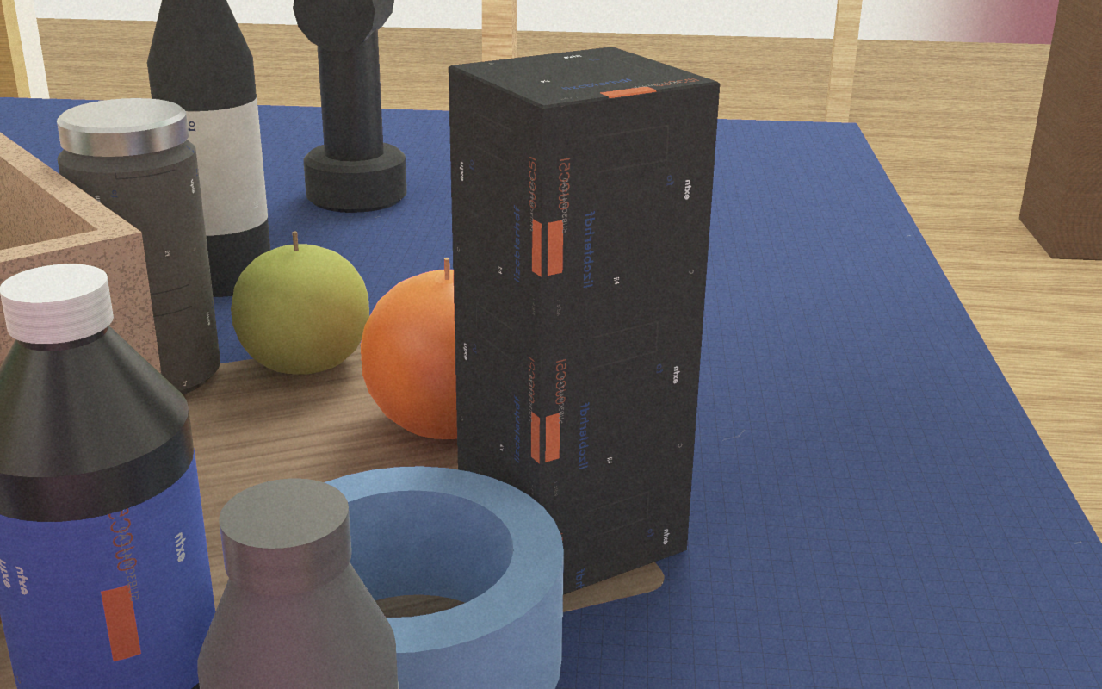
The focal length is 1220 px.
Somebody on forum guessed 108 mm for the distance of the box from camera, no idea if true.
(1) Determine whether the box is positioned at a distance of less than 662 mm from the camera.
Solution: Yep.
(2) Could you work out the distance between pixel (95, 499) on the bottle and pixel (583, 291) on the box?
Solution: 173 mm.
